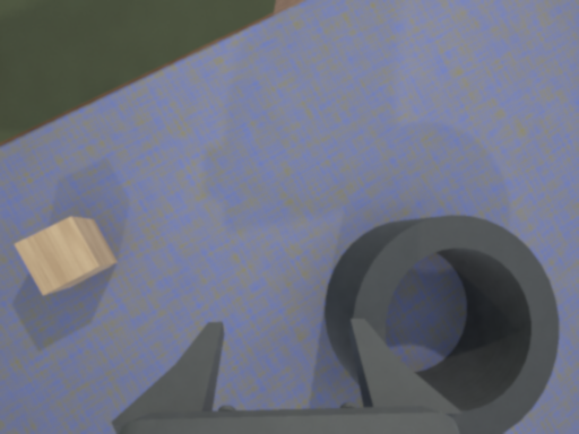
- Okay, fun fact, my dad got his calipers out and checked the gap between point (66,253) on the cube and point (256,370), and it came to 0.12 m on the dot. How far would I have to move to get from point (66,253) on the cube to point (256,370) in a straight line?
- Straight line: 0.12 m.
